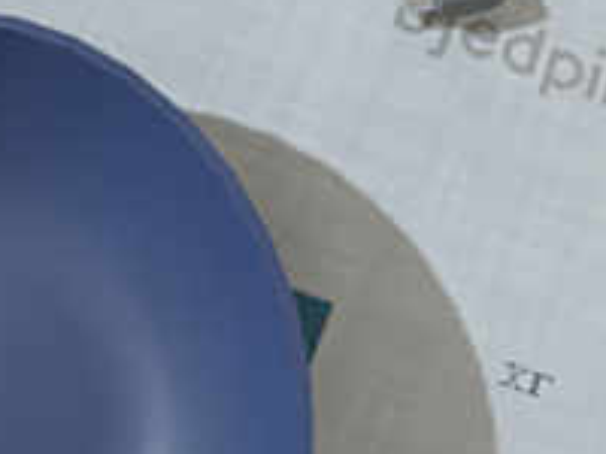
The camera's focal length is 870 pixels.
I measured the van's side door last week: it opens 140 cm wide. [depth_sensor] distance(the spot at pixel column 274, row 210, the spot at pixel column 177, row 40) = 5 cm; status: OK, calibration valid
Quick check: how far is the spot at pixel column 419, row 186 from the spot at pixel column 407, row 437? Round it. About 6 cm
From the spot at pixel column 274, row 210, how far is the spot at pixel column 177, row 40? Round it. 5 cm
